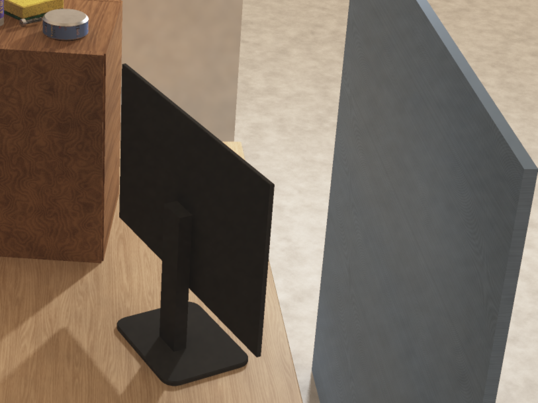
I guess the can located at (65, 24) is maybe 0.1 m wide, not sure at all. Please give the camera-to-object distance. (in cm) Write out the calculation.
Actual span: about 8.4 cm
Edge pixels: (42, 24), (88, 24)
Span in the image = 88 - 42 = 46 px
Focal length: about 1330 px
Depth = focal length * actual span / span in the image = 1330 * 8.4 / 46 = 242.9 cm
